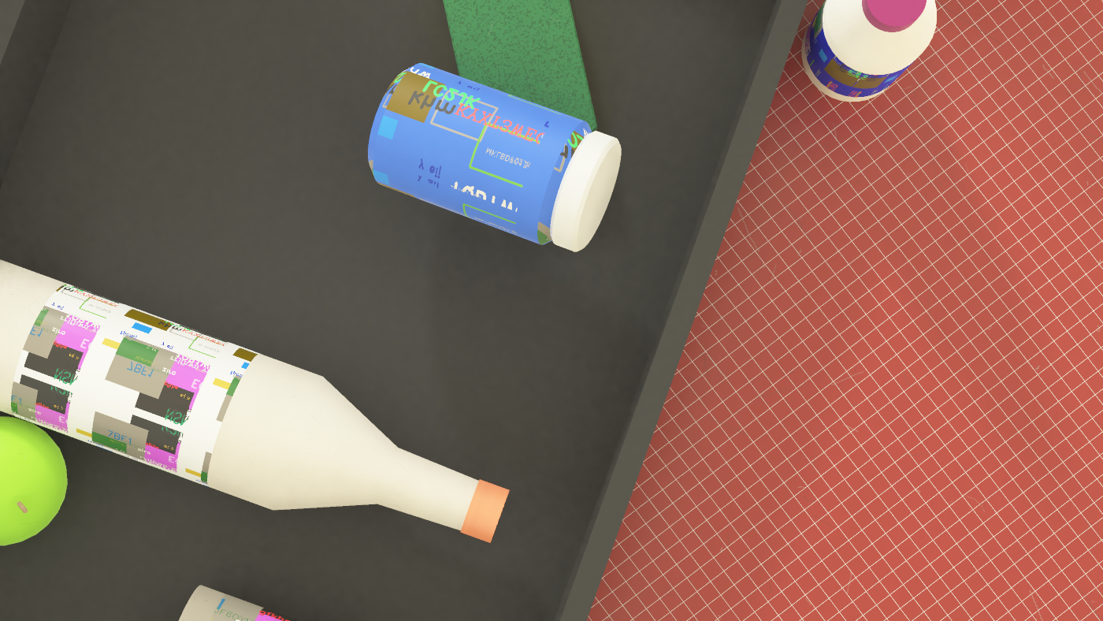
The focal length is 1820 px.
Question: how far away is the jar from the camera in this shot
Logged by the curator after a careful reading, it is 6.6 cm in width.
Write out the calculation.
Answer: True size = 6.6 cm (given)
Edge pixels: (471, 218), (514, 96)
Size in the image = sqrt((514 - 471)^2 + (218 - 96)^2) = 129 px
Depth = focal length * true size / size in the image = 1820 * 6.6 / 129 = 93.1 cm
